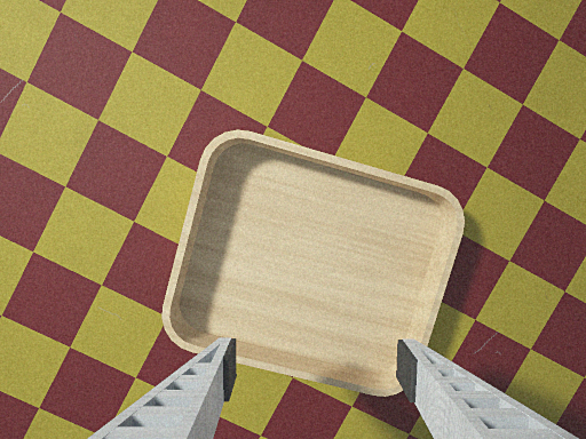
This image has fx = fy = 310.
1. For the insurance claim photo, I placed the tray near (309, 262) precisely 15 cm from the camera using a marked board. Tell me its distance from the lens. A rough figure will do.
Depth: 15 cm.
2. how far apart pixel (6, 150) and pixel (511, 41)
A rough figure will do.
Straight line: 24 cm.
